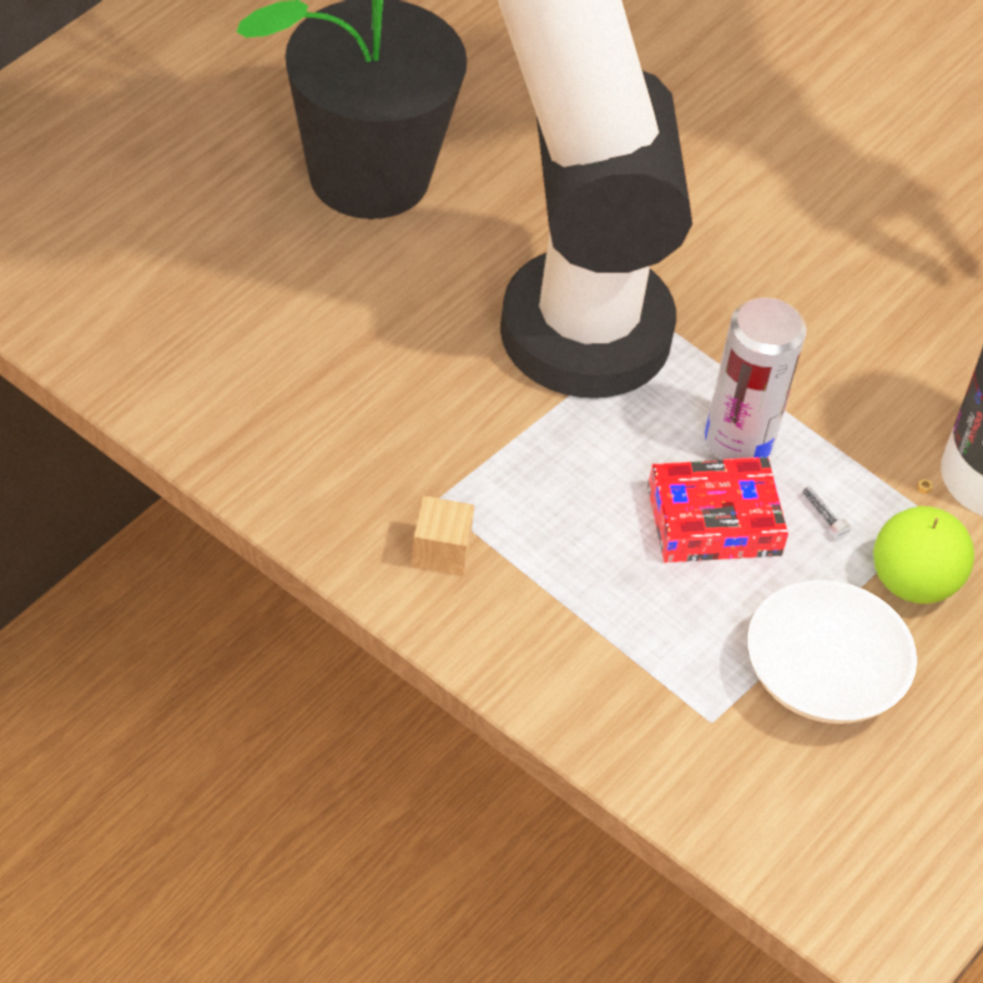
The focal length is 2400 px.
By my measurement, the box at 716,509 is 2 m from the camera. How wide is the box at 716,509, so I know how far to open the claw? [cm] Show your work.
Distance from the camera ~ 200.0 cm (given)
Opposite edges: (654, 513), (780, 506)
Apparent span = sqrt((780 - 654)**2 + (513 - 506)**2) = 126 px
Real span = distance from the camera * apparent span / focal length = 200.0 * 126 / 2400 = 10.5 cm
